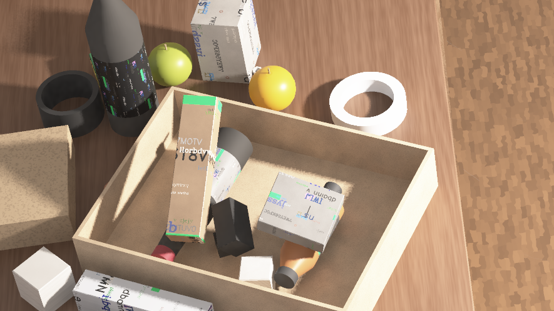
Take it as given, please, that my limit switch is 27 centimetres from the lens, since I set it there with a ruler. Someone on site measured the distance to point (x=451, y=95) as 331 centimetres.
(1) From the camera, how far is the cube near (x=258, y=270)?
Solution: It's 227 centimetres away.
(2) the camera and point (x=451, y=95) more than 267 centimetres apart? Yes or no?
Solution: yes
